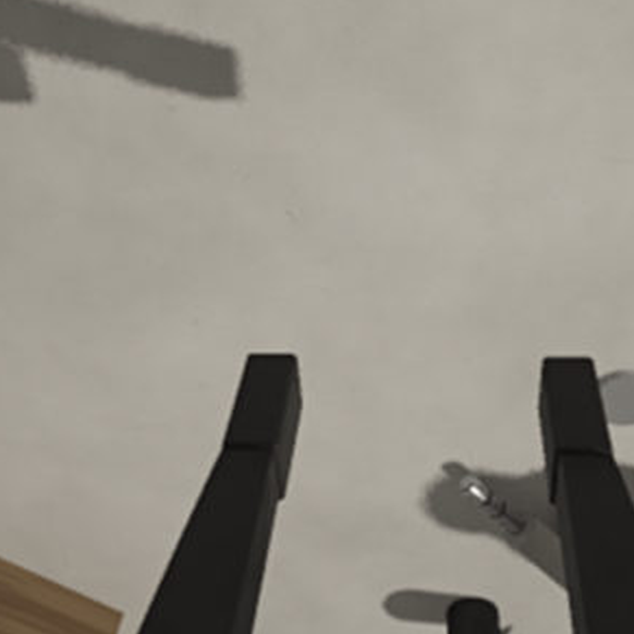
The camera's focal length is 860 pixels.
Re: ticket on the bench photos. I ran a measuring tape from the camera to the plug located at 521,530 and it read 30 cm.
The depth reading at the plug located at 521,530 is 30 cm.
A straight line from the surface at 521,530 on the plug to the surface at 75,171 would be 19 cm long.
